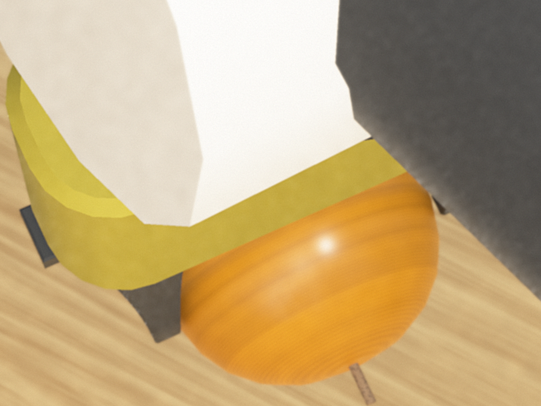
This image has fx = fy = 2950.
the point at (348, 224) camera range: 0.673 m
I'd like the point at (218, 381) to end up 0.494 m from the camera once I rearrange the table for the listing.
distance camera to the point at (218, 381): 0.868 m
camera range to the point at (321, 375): 0.695 m
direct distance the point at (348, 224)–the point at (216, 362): 0.051 m
